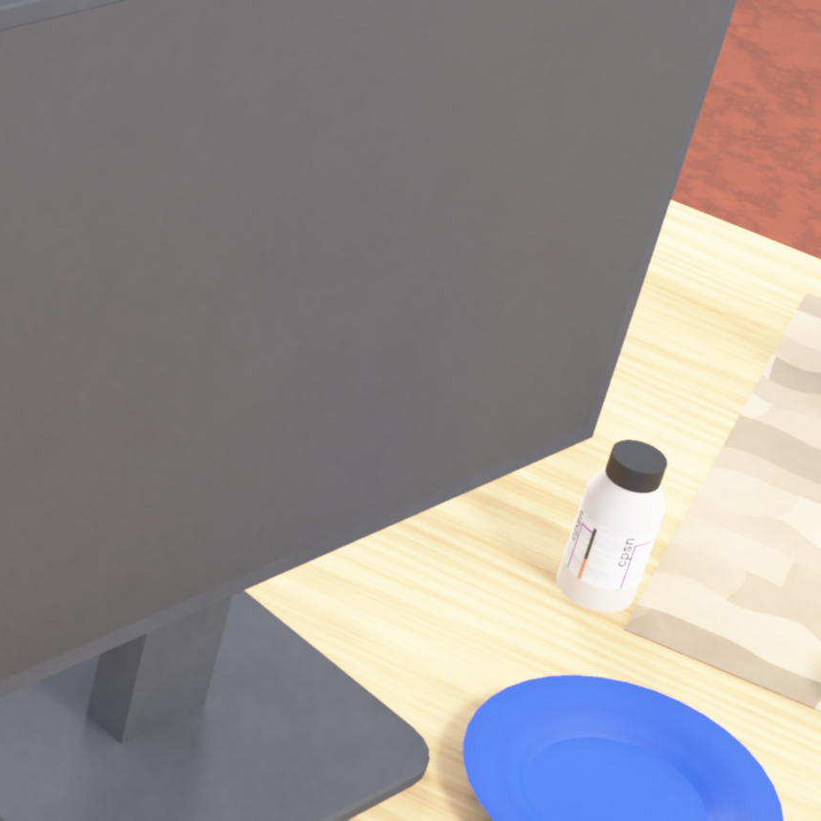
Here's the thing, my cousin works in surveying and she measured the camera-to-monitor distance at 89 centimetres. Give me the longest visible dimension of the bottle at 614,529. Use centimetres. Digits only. 7.2
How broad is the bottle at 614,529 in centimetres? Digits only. 3.1
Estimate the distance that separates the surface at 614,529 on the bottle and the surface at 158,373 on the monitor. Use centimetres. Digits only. 30
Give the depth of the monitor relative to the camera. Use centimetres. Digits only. 89
